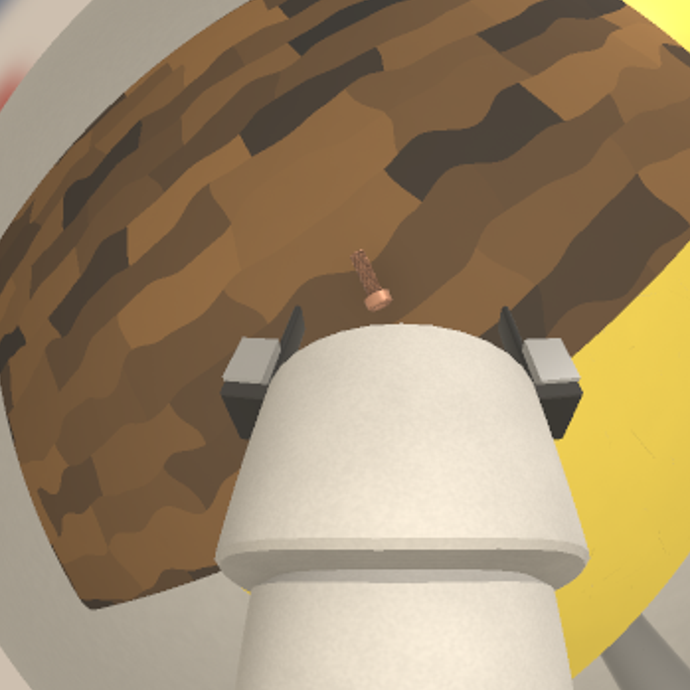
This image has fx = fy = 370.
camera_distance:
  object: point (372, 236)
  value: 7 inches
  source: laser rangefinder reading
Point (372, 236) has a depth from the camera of 7 inches.
